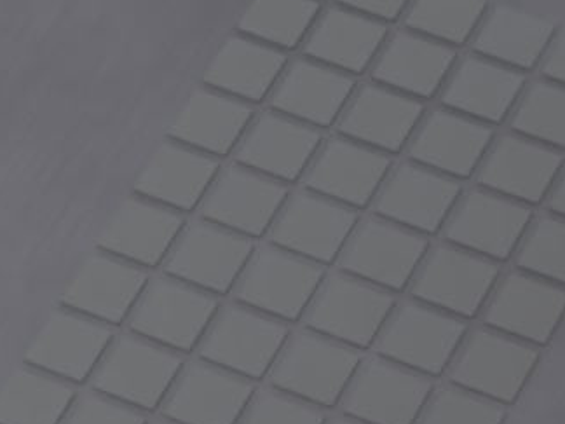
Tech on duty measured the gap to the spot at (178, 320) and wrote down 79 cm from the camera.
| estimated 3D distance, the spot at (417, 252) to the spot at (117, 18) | 7.8 cm |
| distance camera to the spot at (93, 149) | 81.5 cm |
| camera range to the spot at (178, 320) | 79 cm |
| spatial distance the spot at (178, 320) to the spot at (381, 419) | 4.2 cm |
